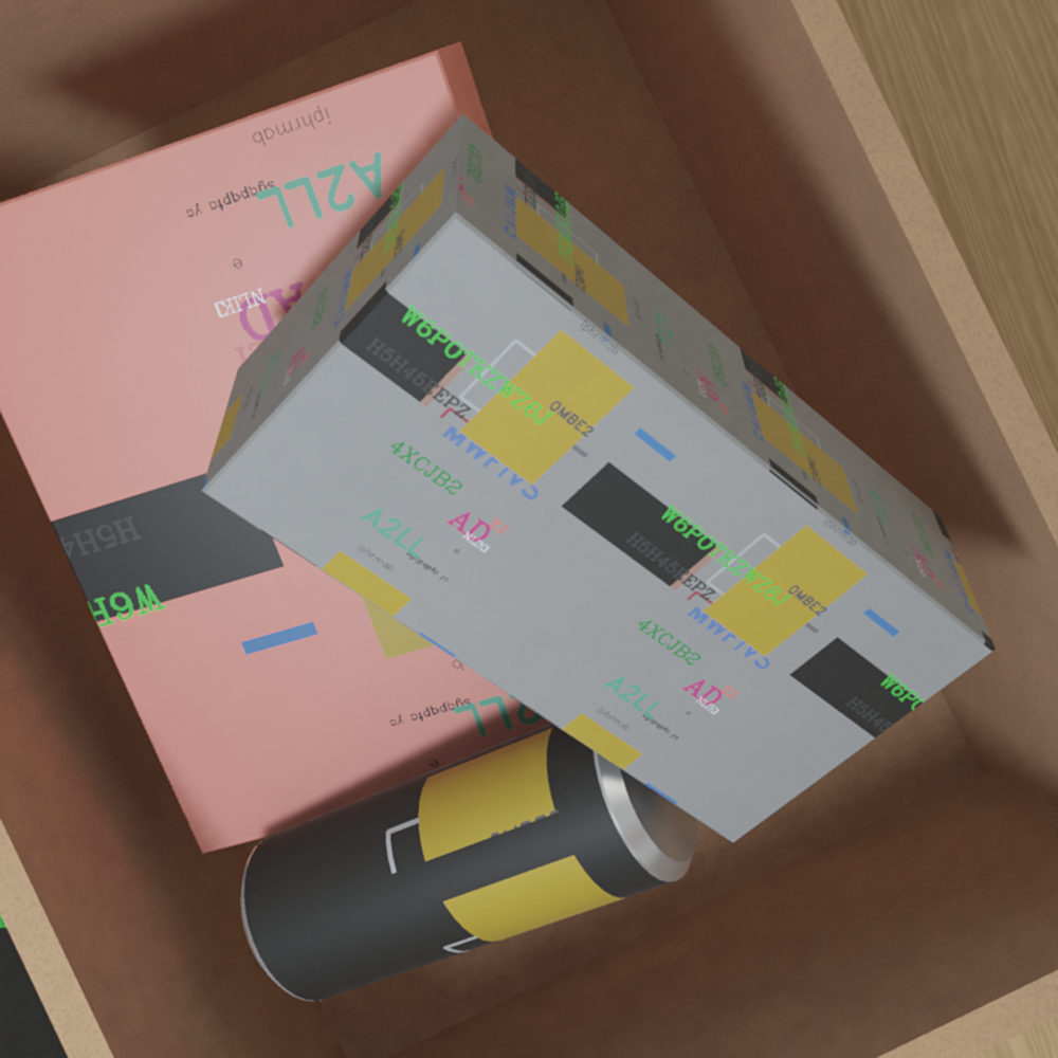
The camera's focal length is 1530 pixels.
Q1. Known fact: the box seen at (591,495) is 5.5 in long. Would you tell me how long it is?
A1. 5.5 in.

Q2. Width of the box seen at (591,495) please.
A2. 3.2 in wide.

